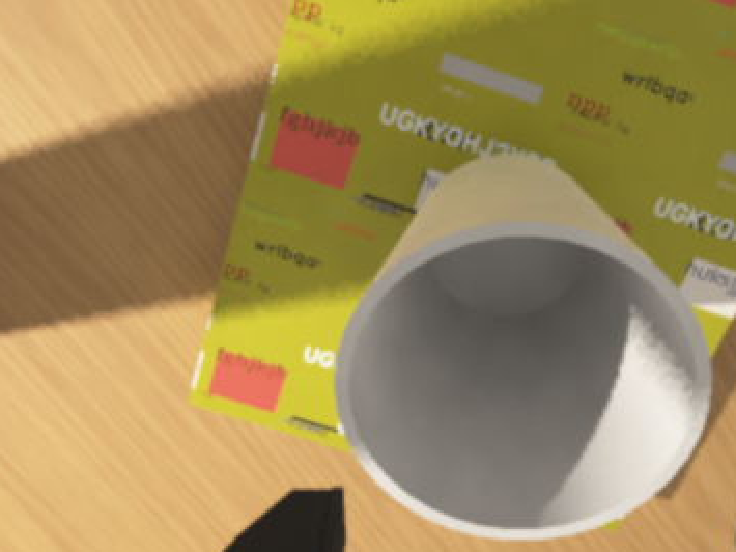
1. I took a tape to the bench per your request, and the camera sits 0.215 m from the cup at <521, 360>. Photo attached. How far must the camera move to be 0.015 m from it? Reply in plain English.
That would be 0.2 m.
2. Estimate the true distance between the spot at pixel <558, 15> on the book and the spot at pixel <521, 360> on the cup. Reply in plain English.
I get 0.097 m.
